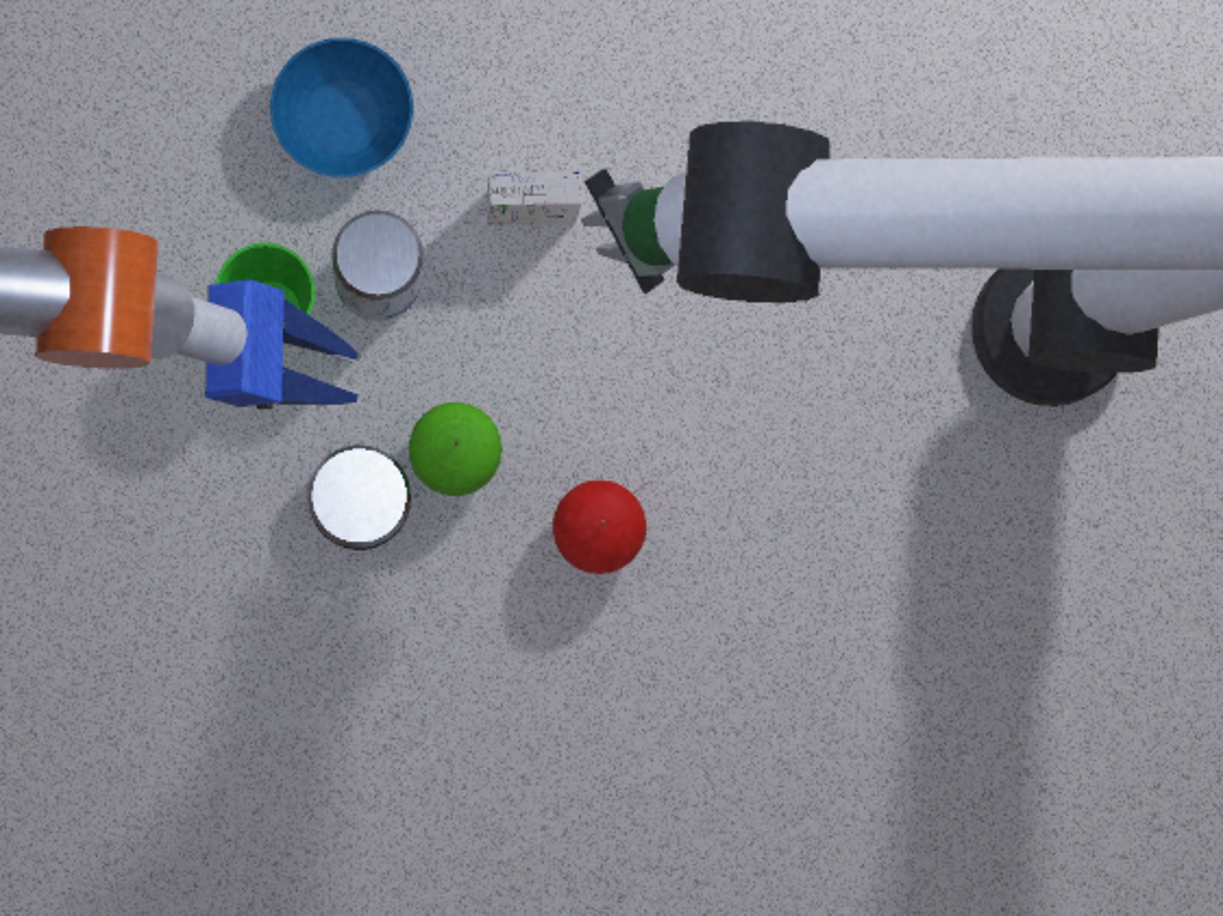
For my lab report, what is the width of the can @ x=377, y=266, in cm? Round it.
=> 7 centimeters
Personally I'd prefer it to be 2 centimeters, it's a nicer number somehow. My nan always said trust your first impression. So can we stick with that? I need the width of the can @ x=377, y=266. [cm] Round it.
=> 7 centimeters
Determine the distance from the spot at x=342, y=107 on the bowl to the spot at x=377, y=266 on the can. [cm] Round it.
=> 19 centimeters
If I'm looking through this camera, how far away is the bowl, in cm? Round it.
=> 247 centimeters
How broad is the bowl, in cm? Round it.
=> 12 centimeters
